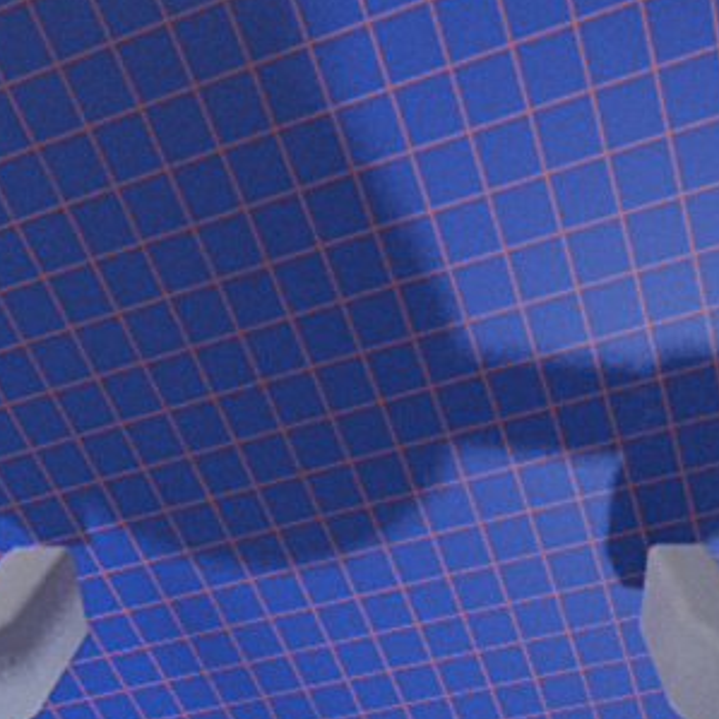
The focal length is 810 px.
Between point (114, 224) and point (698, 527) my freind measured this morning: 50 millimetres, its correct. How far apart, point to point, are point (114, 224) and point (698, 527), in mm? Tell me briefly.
According to the information above, 50 millimetres.
